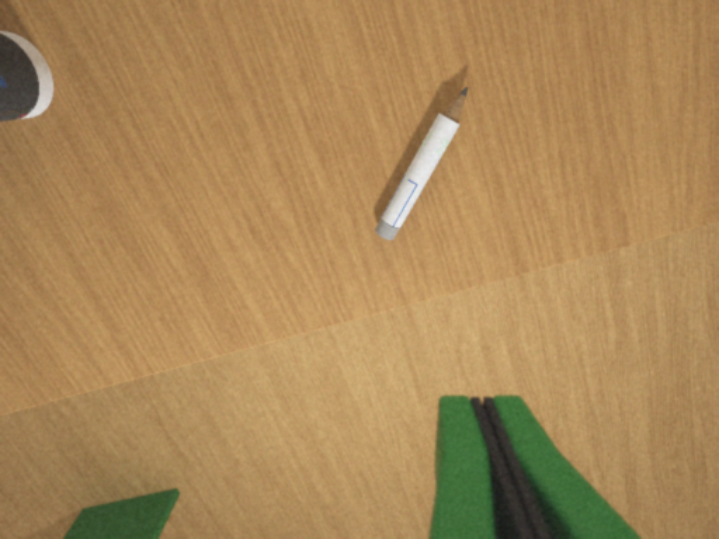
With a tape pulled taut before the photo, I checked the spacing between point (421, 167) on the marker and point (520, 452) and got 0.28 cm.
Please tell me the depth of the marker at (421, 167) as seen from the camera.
It's about 0.335 m away.
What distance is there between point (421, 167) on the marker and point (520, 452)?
It looks closer to 0.276 m, so I'd double-check that 0.28 cm.
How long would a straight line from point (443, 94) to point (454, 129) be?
Roughly 0.028 m.
